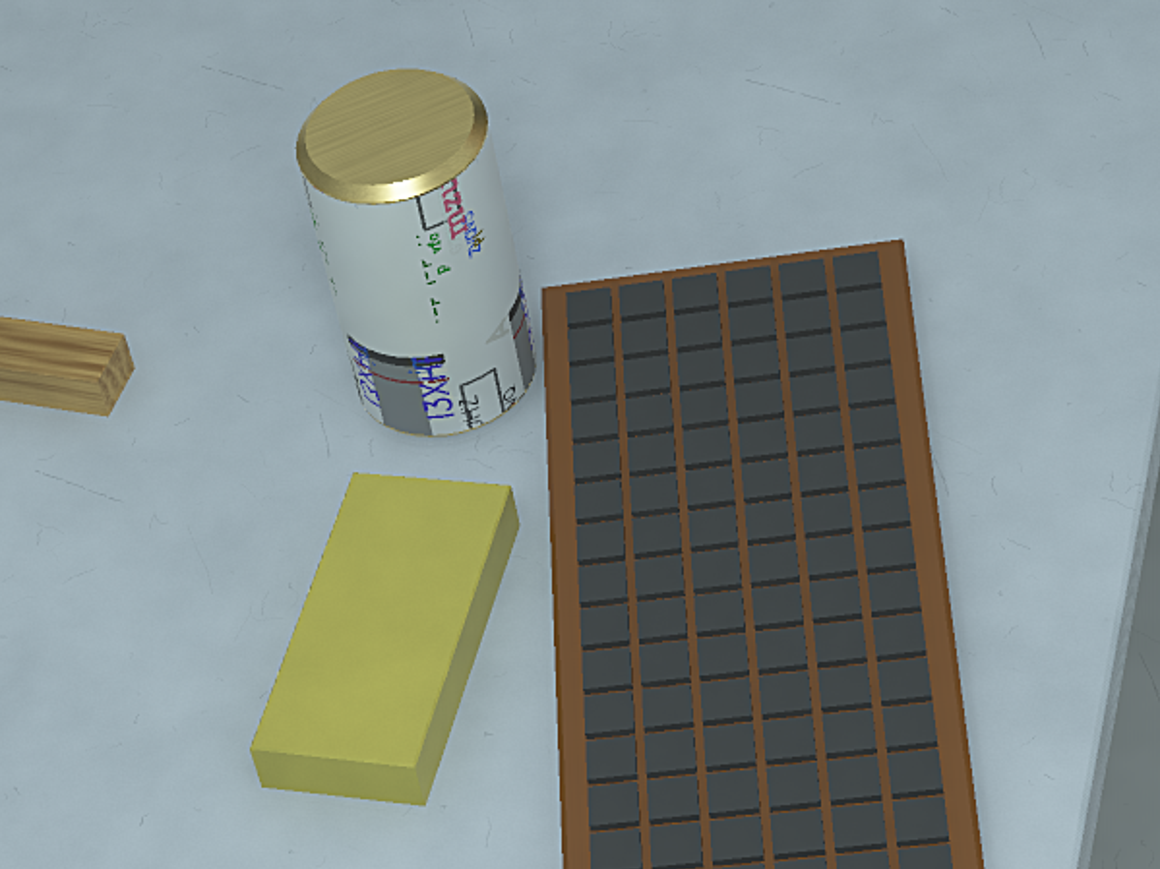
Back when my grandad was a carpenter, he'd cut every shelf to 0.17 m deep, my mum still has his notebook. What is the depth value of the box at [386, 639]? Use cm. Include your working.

True size ≈ 6.2 cm
Endpoints: (303, 608), (472, 665)
Size in pixels = sqrt((472 - 303)^2 + (665 - 608)^2) = 178 px
Focal length ≈ 3690 px
Distance from the camera = focal length * true size / size in pixels = 3690 * 6.2 / 178 = 128.5 cm
